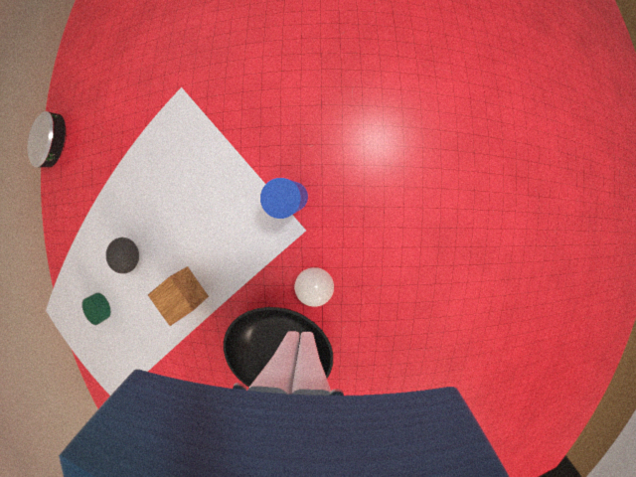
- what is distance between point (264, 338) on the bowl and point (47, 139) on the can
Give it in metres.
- About 0.41 m
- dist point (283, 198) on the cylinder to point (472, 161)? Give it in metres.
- About 0.2 m
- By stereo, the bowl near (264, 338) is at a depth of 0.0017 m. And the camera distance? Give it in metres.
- 0.0017 m can't be right. It looks like about 0.29 m.
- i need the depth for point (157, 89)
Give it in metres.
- About 0.25 m
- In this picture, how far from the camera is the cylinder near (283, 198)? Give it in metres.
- About 0.19 m
